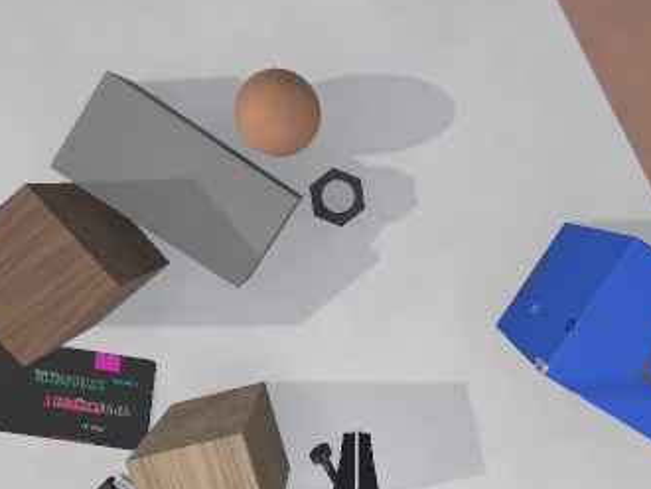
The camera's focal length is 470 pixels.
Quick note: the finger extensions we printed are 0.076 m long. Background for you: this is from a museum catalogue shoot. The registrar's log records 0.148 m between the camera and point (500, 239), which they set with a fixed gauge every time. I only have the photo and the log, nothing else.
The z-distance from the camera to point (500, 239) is 0.148 m.
